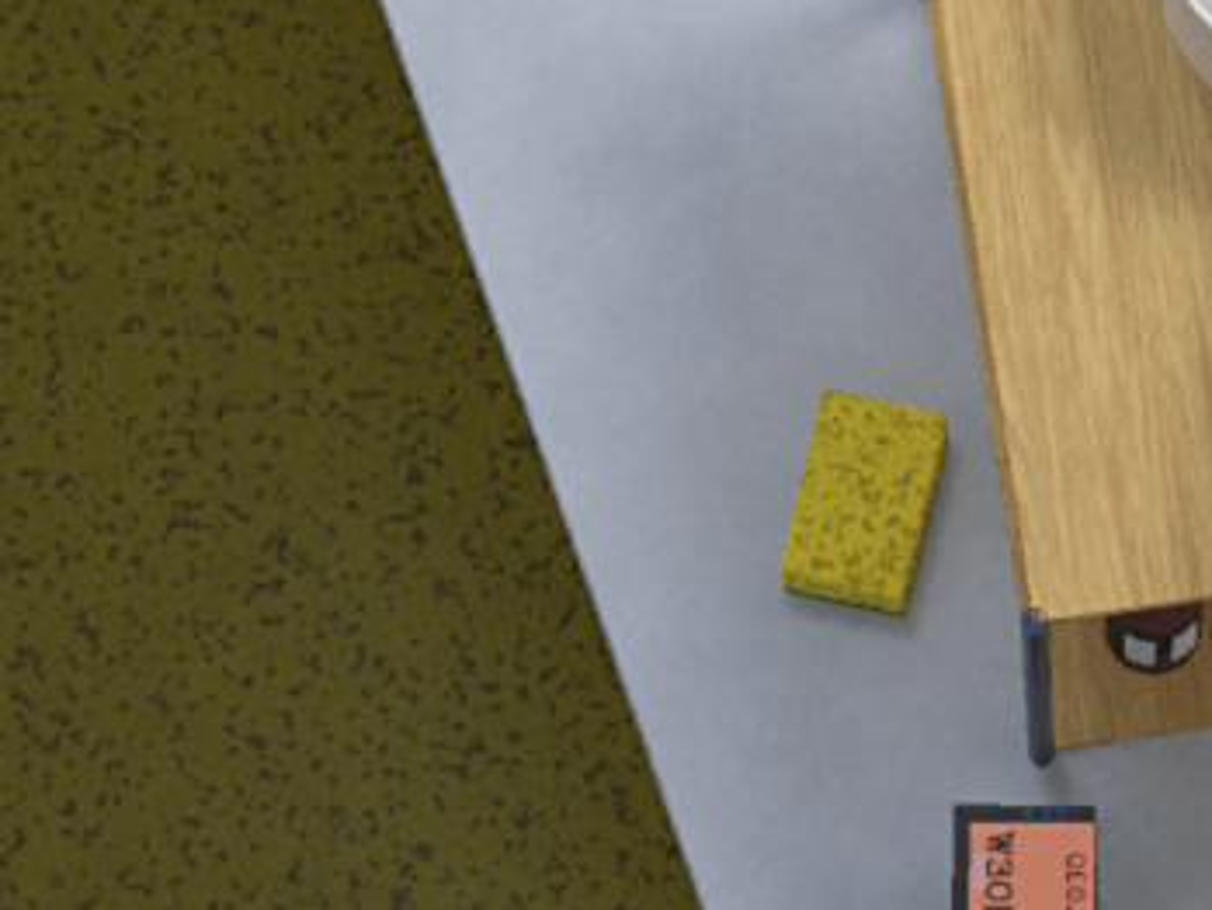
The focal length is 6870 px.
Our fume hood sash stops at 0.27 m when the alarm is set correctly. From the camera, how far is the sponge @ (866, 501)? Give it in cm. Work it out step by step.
Actual size ≈ 6.1 cm
Edges: (800, 487), (928, 518)
Size in the image = √((928 - 800)² + (518 - 487)²) = 132 px
Distance from the camera = focal length · actual size / size in the image = 6870 · 6.1 / 132 = 317.5 cm
